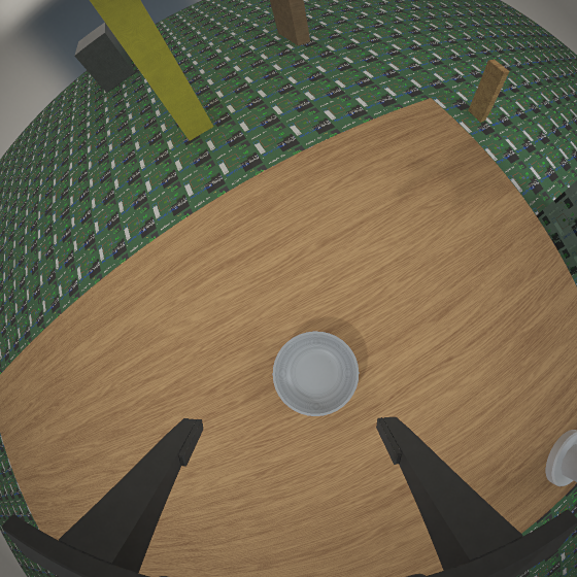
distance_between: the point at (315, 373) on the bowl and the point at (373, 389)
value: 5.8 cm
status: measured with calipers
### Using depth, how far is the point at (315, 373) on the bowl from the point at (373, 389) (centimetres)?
5.8 cm.

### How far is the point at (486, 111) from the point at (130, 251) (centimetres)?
177.8 cm.

